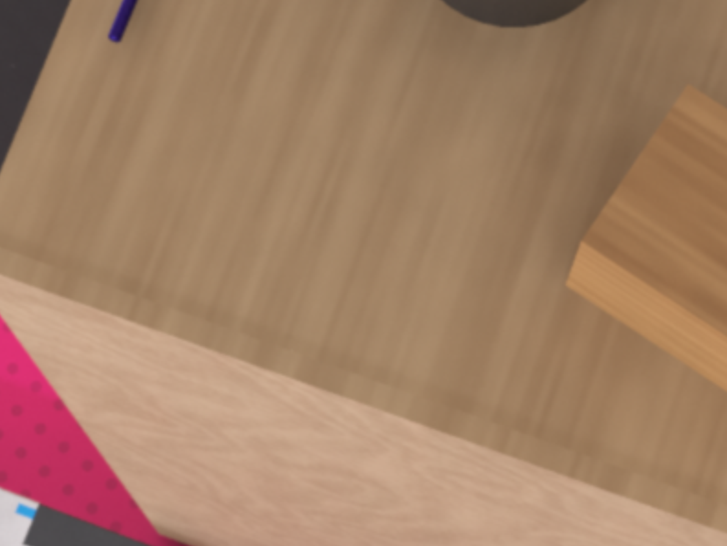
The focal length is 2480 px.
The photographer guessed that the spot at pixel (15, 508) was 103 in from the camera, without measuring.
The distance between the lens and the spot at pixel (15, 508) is 49 in.
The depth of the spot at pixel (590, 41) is 27 in.
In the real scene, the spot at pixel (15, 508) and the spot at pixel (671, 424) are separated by 25 in, point to point.
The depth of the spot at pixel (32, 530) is 49 in.
